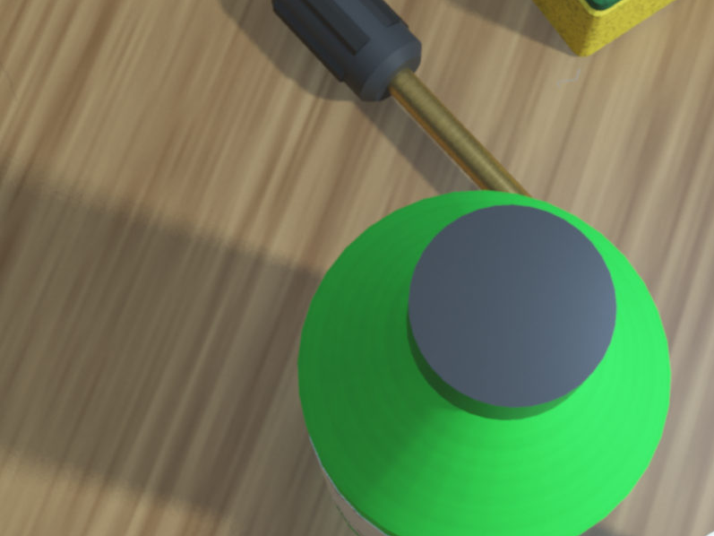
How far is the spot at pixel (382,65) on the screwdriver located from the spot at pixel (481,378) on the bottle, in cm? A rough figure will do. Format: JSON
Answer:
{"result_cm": 18}
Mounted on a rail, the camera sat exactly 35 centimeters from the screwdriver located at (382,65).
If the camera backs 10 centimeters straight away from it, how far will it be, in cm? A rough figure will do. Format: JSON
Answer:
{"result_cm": 45}
